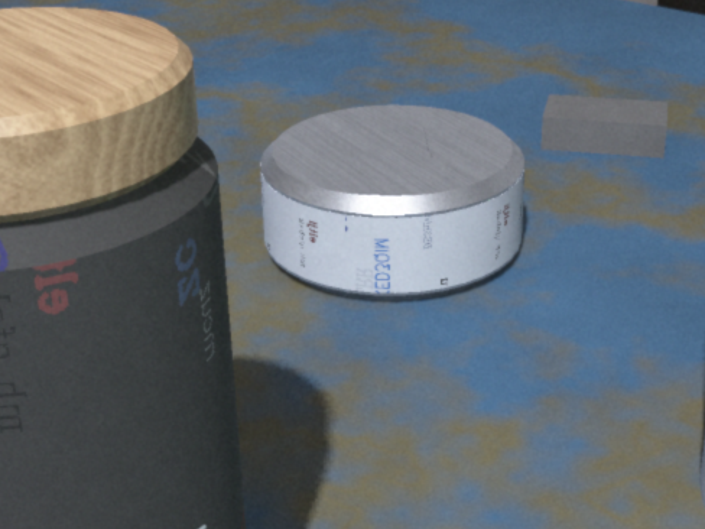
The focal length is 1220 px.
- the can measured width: 8.1 centimetres.
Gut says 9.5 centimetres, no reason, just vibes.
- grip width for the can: 8.1 centimetres.
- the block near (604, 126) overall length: 4.7 centimetres.
